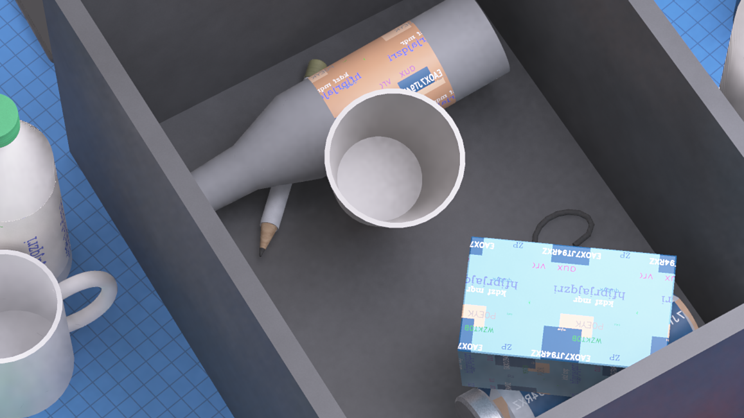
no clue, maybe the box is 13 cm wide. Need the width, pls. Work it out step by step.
Distance from the camera ~ 170.8 cm
Edge pixels: (462, 311), (669, 330)
Span in the image = sqrt((669 - 462)**2 + (330 - 311)**2) = 208 px
Focal length ~ 2940 px
True span = distance from the camera * span in the image / focal length = 170.8 * 208 / 2940 = 12.1 cm
